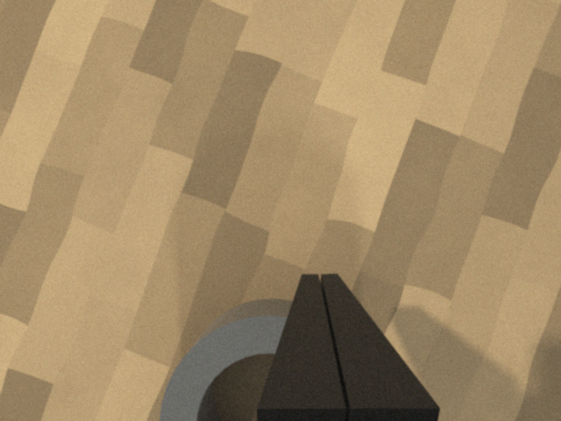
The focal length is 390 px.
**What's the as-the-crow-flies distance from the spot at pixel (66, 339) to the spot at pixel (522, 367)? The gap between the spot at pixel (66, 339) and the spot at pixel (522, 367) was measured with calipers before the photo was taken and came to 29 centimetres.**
29 centimetres

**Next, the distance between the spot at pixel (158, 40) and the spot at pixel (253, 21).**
Roughly 6.4 centimetres

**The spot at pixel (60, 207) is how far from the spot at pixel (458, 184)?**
Roughly 25.8 centimetres

